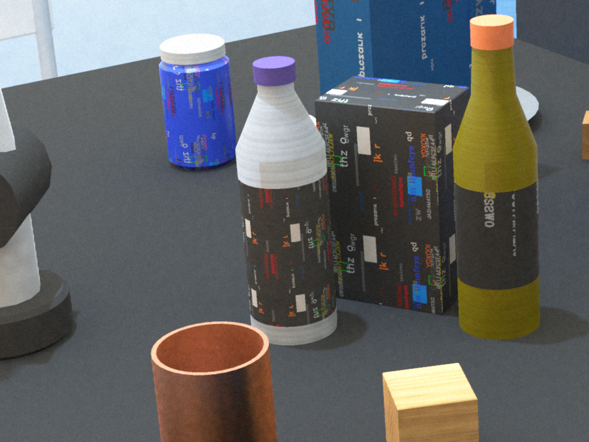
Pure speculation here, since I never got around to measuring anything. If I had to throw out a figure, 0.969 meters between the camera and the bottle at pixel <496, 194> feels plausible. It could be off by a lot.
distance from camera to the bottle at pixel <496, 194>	1.11 meters
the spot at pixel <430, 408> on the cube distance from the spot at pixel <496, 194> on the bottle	0.203 meters
